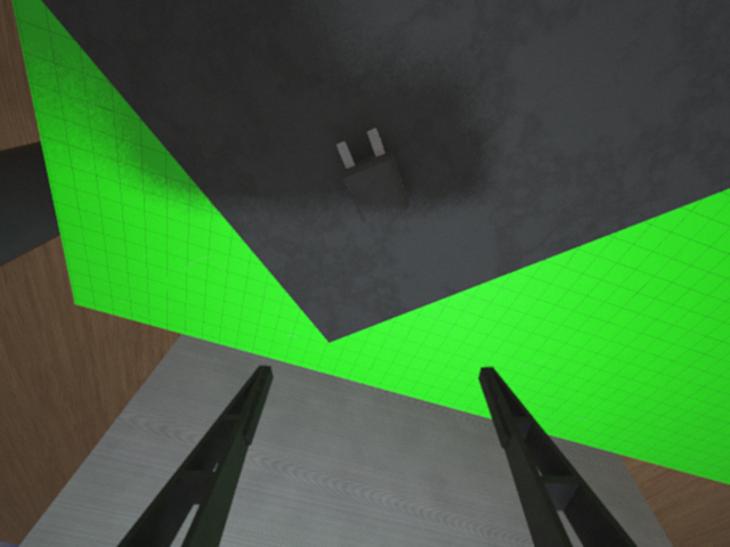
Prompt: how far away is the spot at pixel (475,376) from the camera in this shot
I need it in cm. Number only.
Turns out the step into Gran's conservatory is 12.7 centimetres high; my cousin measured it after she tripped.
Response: 34.9

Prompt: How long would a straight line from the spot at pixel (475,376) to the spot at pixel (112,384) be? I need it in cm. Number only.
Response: 188.9

